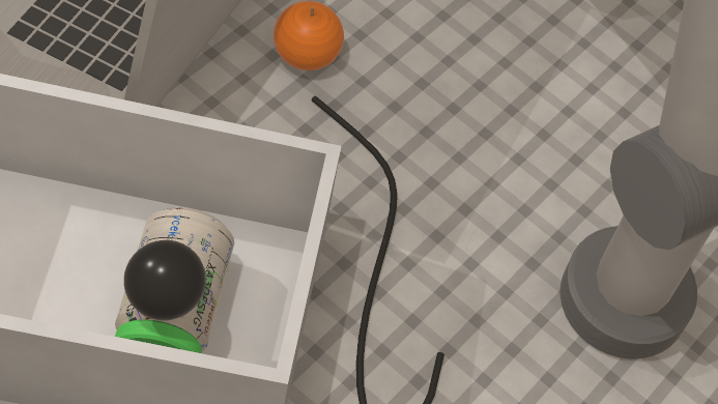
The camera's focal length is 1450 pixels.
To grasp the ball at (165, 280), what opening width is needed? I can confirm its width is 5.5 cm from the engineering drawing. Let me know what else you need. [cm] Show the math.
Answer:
Real size ~ 5.5 cm (your figure)
So the width is 5.5 cm.
